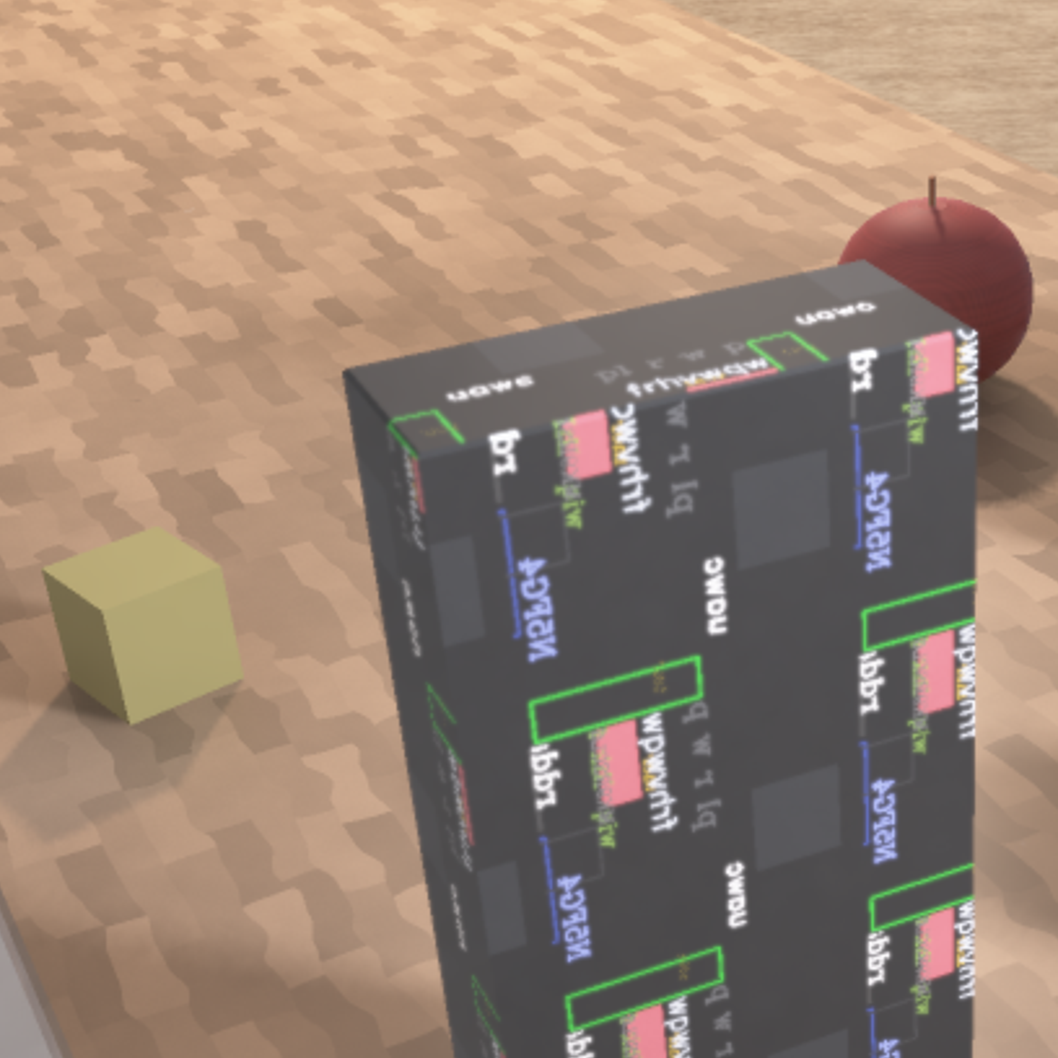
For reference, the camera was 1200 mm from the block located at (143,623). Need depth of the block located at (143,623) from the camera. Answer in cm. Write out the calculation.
Depth = 120.0 cm (your figure)
There's nothing to calculate: the depth is 120.0 cm.
